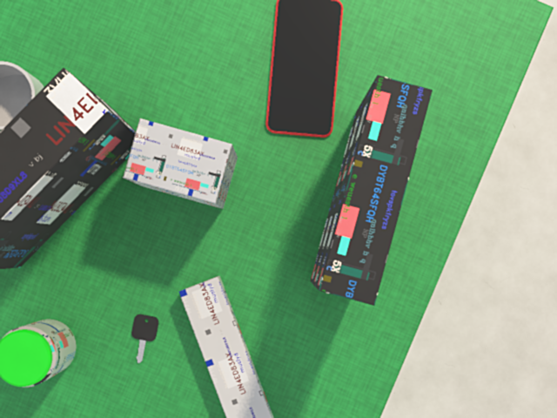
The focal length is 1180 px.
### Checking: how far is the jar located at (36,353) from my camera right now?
The camera sees the jar located at (36,353) at a depth of 1153 mm.

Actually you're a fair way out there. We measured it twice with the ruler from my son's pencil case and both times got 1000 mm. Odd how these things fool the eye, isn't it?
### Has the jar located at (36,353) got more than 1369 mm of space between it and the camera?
no

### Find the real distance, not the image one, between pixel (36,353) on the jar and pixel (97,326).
As the crow flies, pixel (36,353) on the jar to pixel (97,326) is 127 mm.

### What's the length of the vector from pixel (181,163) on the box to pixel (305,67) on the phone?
Taking depth into account, pixel (181,163) on the box and pixel (305,67) on the phone are 200 mm apart.

